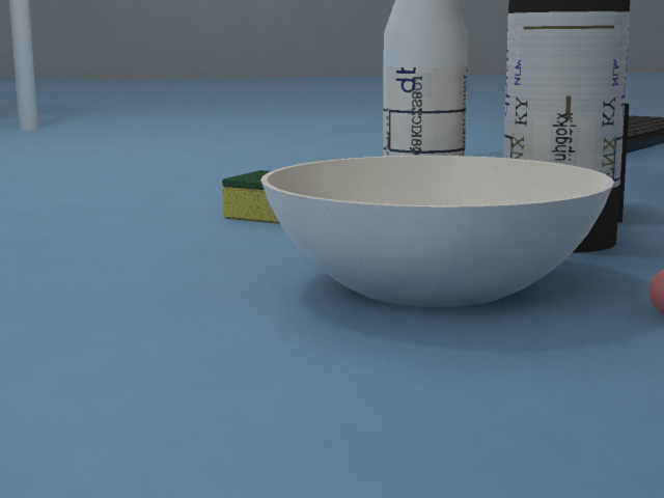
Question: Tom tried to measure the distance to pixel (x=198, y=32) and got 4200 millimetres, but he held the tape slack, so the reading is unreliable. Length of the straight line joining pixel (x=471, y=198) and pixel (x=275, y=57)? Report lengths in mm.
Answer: Roughly 2707 millimetres in a straight line.

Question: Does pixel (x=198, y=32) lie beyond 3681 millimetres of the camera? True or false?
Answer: False

